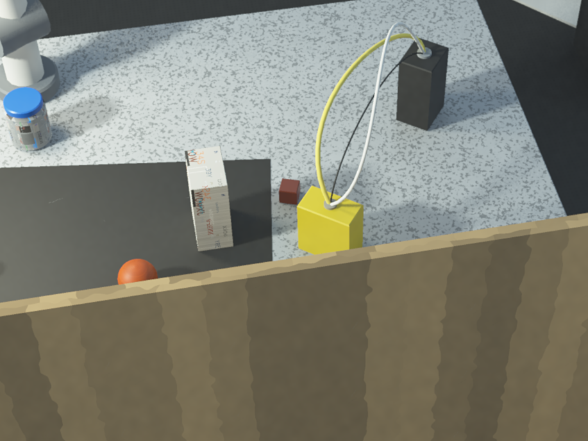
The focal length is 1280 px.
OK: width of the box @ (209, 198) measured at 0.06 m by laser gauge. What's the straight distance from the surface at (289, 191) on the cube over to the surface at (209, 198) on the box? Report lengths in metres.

Roughly 0.19 m

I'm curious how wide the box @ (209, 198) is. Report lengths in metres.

0.06 m

